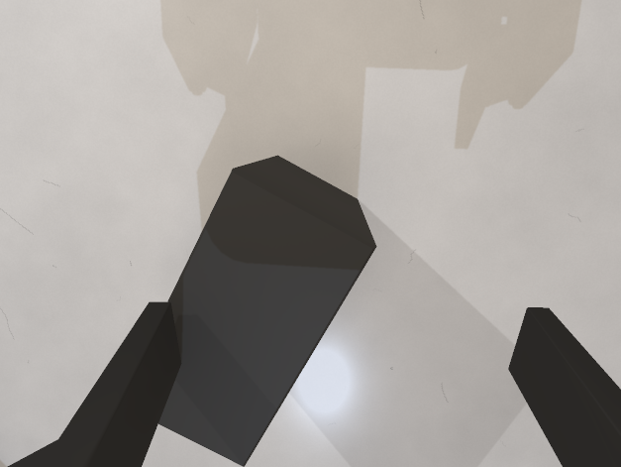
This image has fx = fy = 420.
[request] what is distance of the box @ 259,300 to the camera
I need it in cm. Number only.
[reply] 12
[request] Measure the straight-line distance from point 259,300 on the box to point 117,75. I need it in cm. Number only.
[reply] 14
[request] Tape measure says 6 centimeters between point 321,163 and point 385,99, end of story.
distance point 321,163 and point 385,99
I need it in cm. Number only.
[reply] 6
